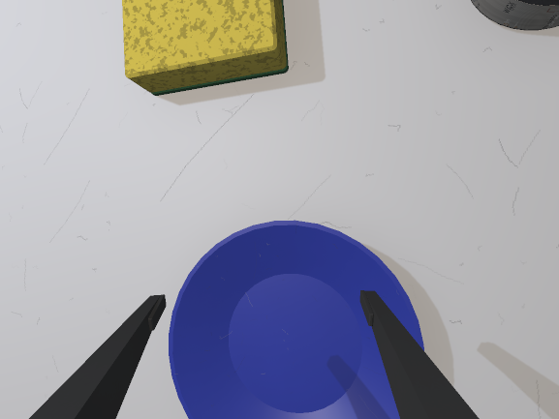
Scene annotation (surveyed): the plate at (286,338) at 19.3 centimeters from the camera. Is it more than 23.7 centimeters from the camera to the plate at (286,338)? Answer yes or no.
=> No.
